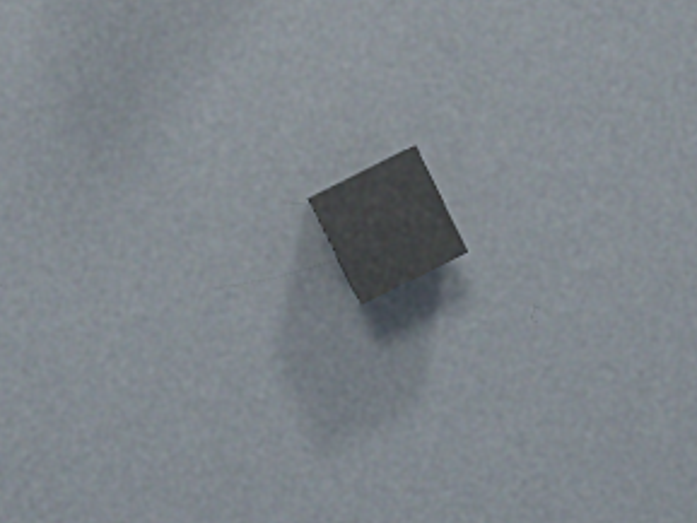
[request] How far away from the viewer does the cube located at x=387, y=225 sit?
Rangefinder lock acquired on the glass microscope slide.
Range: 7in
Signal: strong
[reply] 10.5in.
